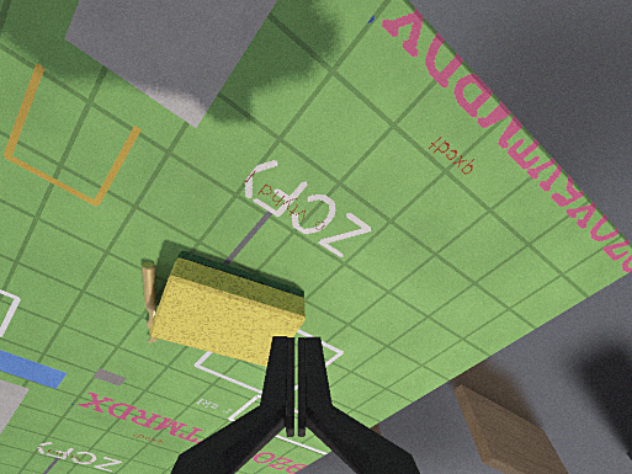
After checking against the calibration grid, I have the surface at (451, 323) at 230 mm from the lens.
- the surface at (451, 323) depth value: 230 mm
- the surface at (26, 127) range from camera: 144 mm
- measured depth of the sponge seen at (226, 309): 181 mm
